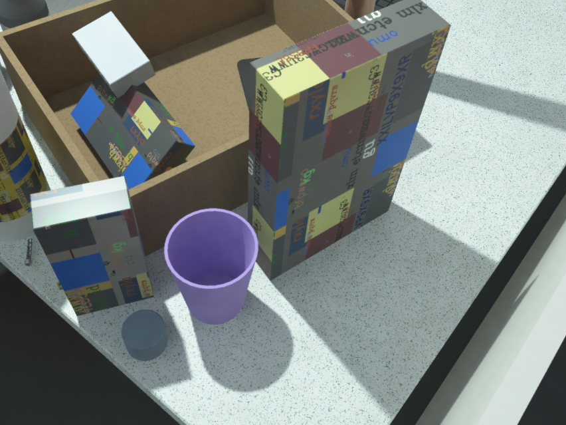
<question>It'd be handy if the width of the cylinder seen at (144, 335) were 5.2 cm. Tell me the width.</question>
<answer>Around 4.1 cm.</answer>
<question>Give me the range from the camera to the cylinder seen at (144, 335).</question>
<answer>Around 62.3 cm.</answer>
